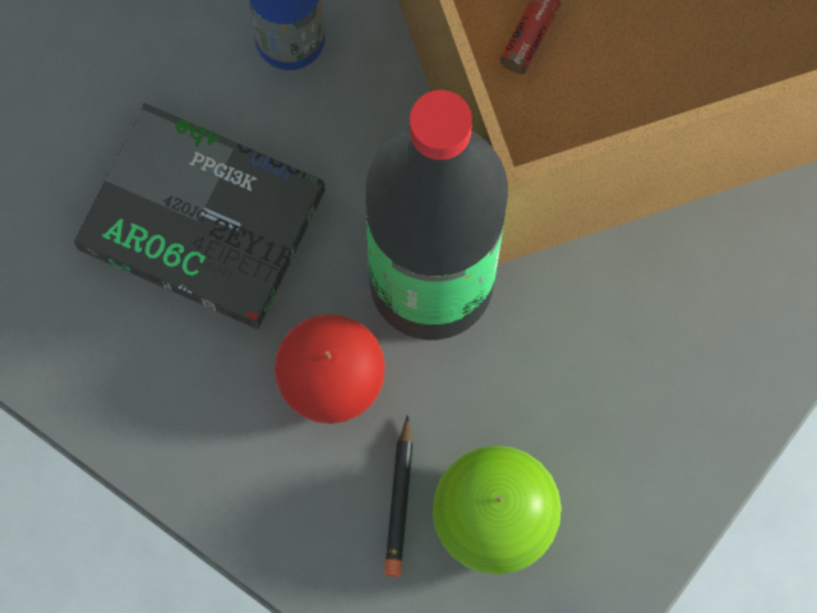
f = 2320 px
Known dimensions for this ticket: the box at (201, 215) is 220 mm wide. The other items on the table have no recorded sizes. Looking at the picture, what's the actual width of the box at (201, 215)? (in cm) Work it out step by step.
Real size = 22.0 cm, as given
No estimate is needed, so the answer is 22.0 cm.
